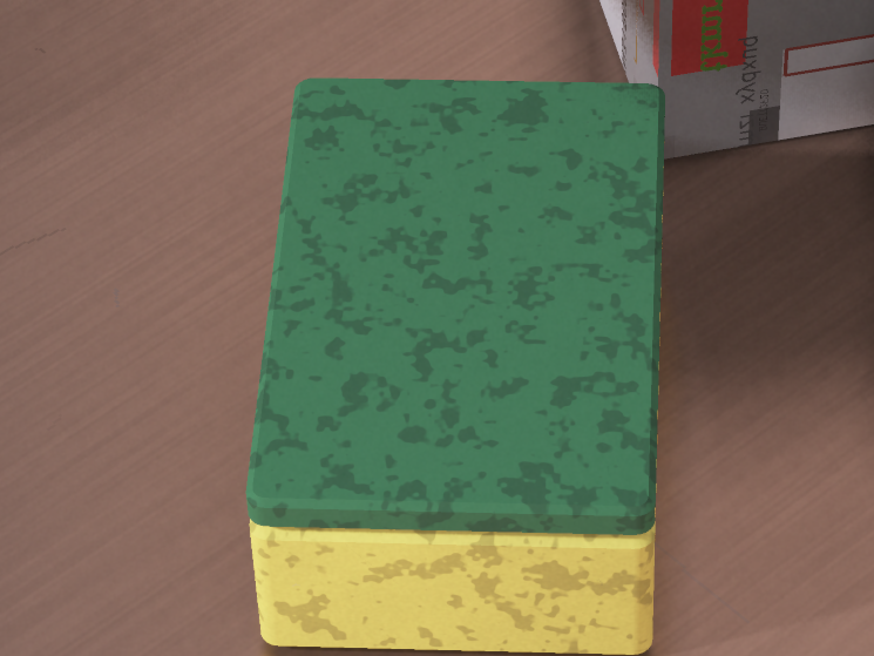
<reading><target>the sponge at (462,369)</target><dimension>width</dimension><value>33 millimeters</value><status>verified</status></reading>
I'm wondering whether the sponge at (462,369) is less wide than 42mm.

yes

